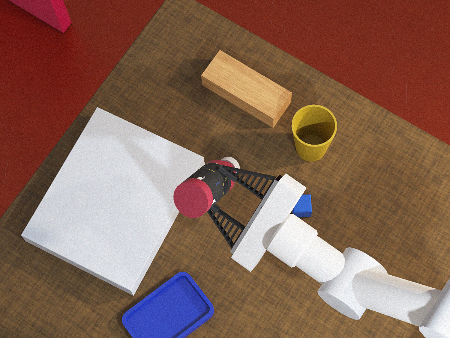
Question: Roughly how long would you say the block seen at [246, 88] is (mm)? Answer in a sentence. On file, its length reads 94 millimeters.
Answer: The true length of the block seen at [246, 88], not its pixel size, is 94 millimeters.

